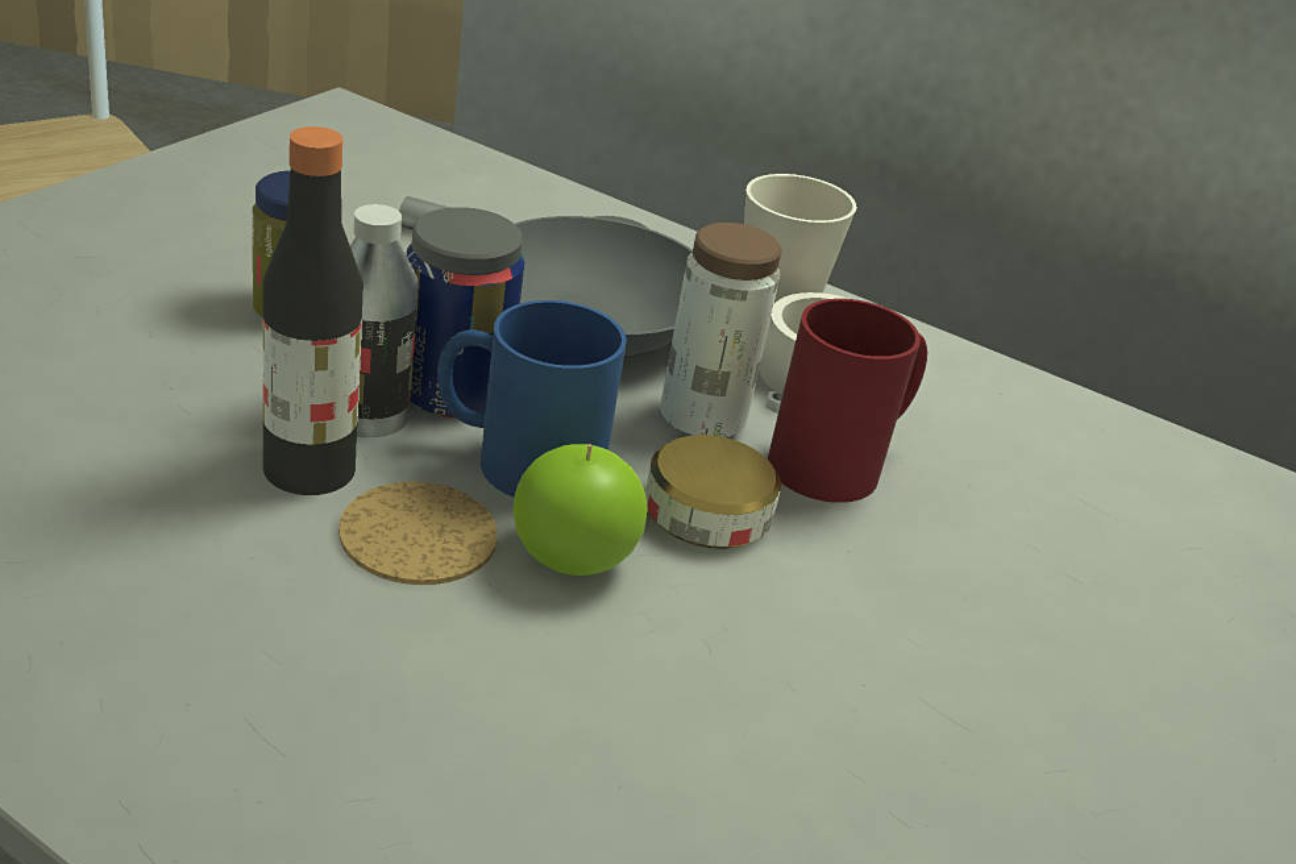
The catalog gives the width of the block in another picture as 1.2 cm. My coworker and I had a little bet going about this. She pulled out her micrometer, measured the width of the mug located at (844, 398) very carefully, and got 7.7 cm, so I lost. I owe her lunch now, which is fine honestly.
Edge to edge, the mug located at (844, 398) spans 7.7 cm.
